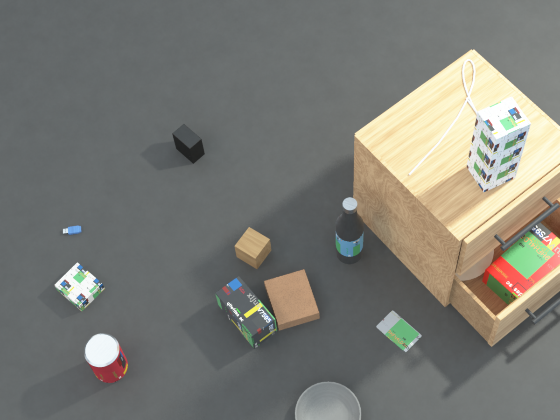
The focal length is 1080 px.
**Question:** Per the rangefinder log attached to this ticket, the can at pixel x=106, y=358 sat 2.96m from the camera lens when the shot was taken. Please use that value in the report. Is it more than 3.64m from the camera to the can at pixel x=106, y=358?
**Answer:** no

